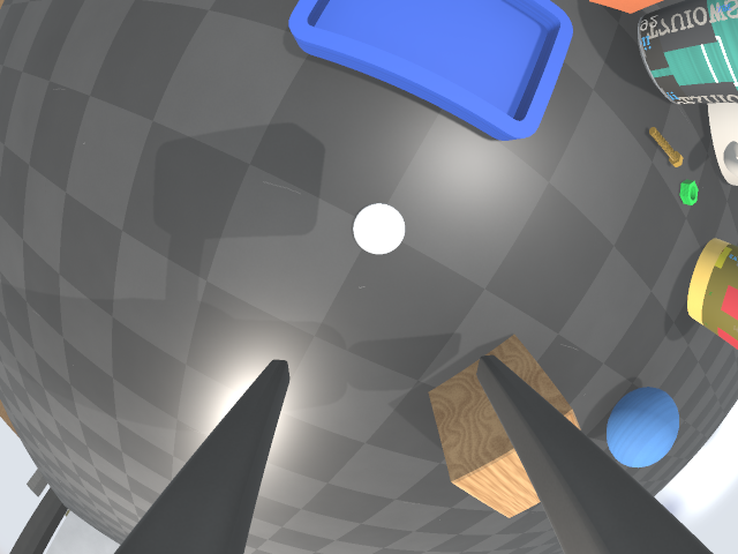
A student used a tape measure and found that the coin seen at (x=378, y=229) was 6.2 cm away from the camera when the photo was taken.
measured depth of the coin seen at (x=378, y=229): 6.2 cm
